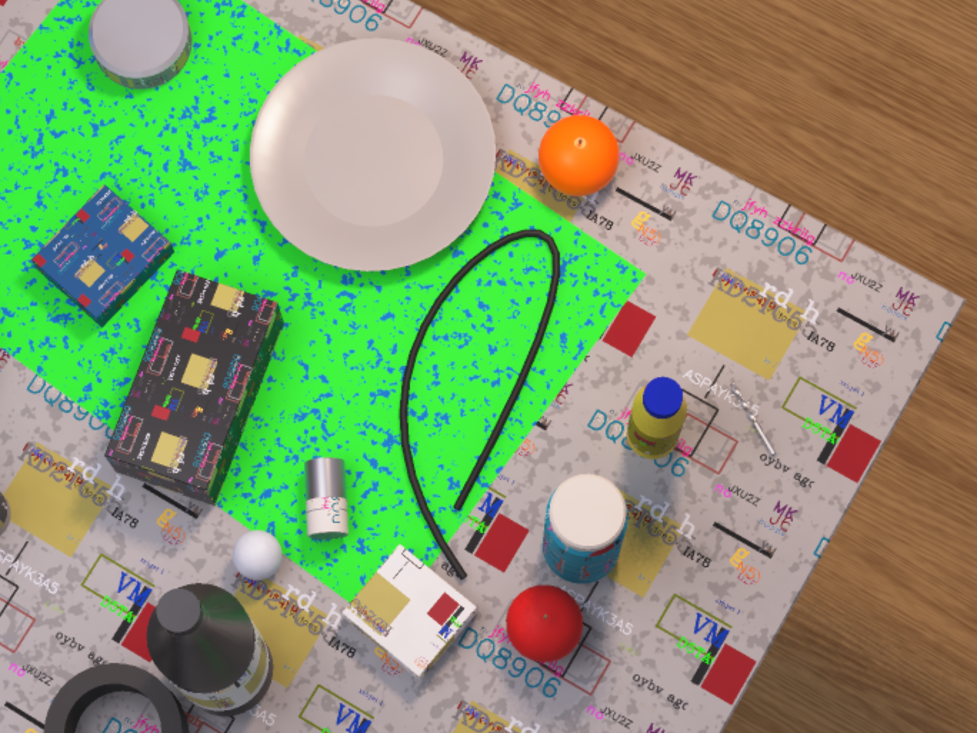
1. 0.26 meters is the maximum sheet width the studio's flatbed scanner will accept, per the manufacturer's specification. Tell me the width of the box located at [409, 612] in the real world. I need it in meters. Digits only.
0.08
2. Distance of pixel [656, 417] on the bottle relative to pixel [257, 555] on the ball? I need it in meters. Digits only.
0.33
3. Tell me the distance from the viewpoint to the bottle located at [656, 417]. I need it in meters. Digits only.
1.84
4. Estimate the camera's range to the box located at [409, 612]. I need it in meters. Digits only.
1.9
